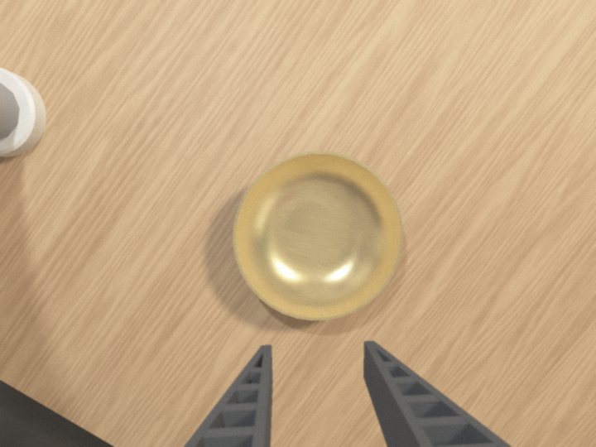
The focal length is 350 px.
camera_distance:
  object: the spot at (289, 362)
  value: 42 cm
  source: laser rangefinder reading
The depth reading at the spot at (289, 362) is 42 cm.
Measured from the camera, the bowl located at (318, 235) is 40.3 cm away.
